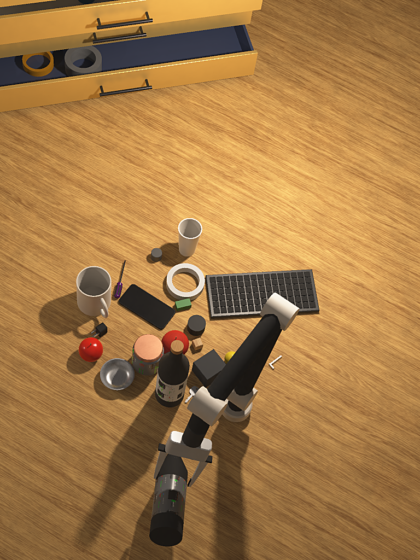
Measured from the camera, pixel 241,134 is 3.11 m away.
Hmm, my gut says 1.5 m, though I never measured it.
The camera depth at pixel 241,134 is 3.11 m.
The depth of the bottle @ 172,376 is 2.5 m.
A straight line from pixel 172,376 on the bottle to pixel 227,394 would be 0.25 m long.
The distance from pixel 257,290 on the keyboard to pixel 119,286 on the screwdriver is 0.38 m.
